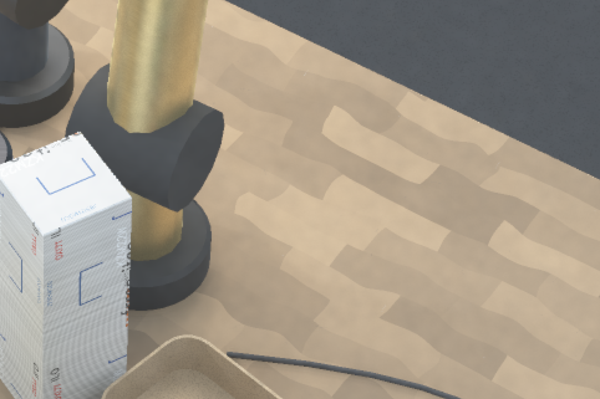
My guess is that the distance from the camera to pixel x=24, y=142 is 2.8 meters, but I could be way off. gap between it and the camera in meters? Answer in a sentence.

The range from the camera to pixel x=24, y=142 is 2.5 meters.

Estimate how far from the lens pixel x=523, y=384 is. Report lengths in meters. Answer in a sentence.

Pixel x=523, y=384 sits 2.4 meters from the camera.

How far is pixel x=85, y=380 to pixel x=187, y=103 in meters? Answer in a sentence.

Taking depth into account, pixel x=85, y=380 and pixel x=187, y=103 are 0.2 meters apart.

